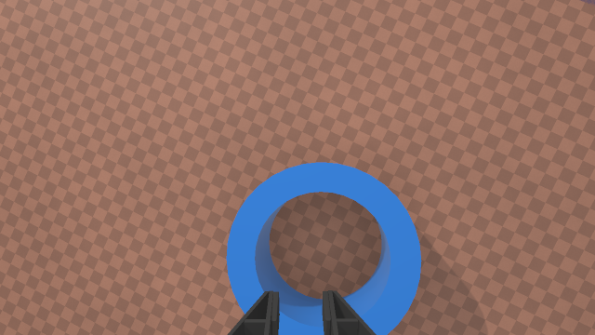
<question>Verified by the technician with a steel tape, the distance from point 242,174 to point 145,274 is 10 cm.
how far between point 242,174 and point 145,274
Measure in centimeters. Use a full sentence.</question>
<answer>The segment joining point 242,174 and point 145,274 has a length of 10 cm.</answer>
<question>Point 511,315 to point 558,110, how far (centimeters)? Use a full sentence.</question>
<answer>A string stretched from point 511,315 to point 558,110 would measure 14 cm.</answer>
